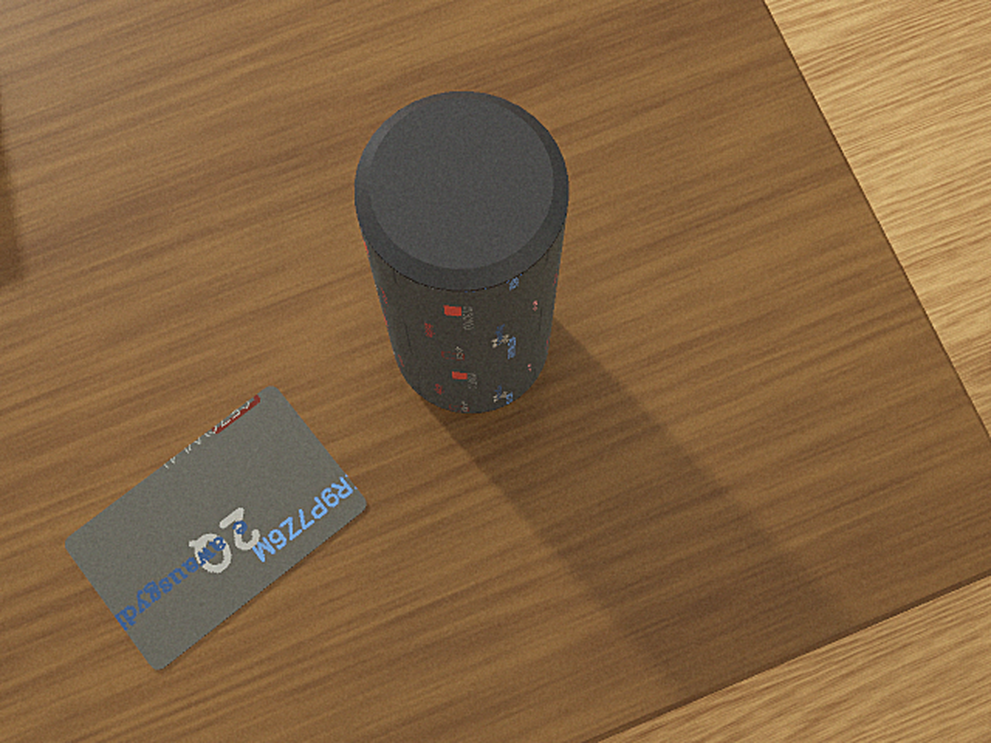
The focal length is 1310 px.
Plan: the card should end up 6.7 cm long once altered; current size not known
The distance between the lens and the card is 43.1 cm.
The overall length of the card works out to 8.6 cm.
